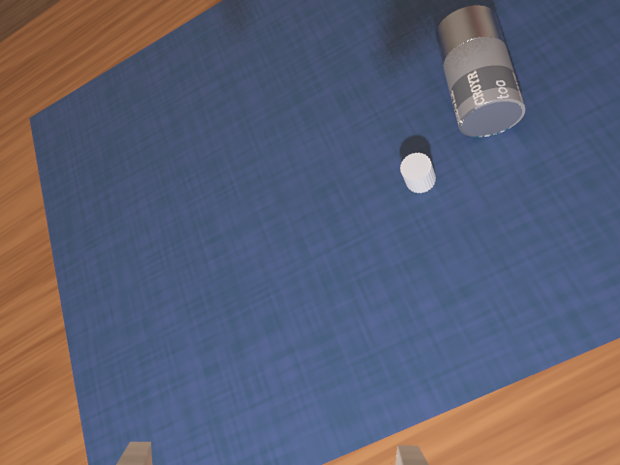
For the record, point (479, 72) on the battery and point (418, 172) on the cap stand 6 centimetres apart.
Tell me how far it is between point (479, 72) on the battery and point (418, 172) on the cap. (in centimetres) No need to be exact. 6 centimetres.
